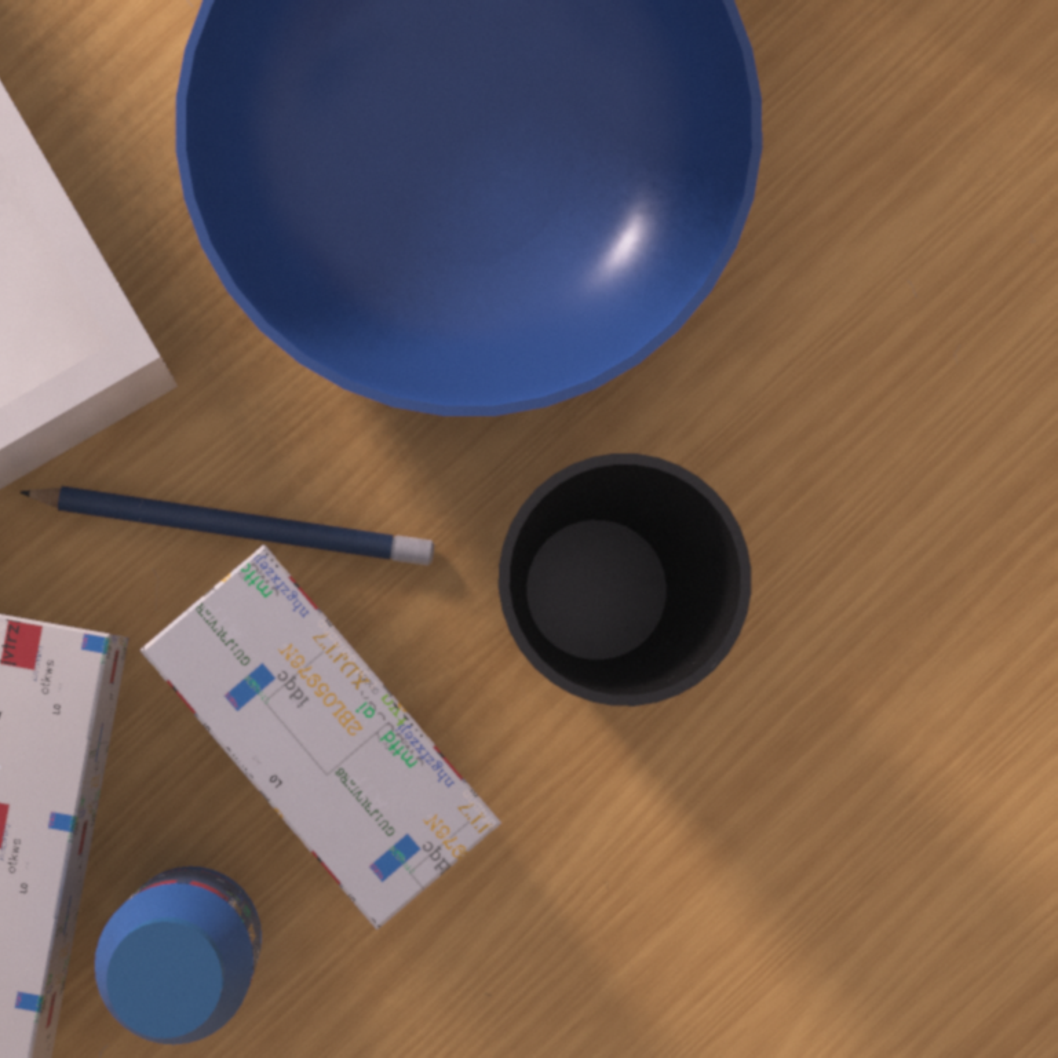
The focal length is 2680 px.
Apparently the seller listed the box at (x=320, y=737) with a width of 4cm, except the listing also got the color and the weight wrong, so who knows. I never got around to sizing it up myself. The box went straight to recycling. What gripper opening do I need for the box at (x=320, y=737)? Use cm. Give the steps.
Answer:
Distance: about 63.8 cm
Edges: (259, 789), (382, 685)
Apparent size = sqrt((382 - 259)^2 + (789 - 685)^2) = 161 px
Physical size = distance * apparent size / focal length = 63.8 * 161 / 2680 = 3.8 cm
